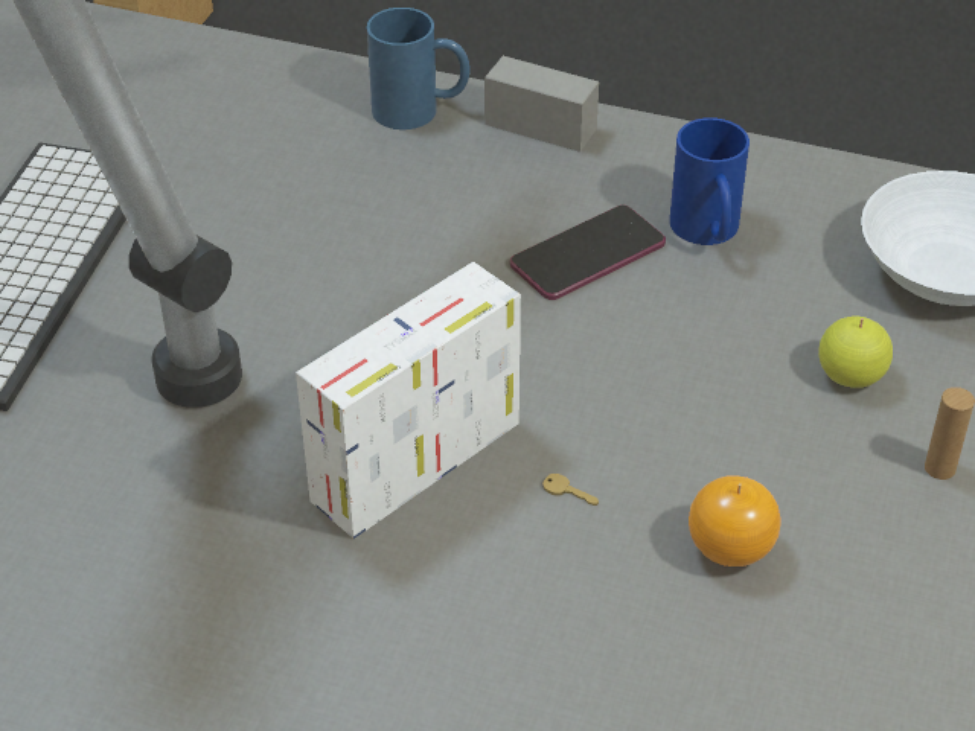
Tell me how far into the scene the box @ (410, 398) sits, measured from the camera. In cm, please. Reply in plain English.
Around 140 cm.
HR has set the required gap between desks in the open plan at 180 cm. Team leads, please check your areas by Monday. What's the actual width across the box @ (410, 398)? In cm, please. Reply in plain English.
My estimate is 21 cm.
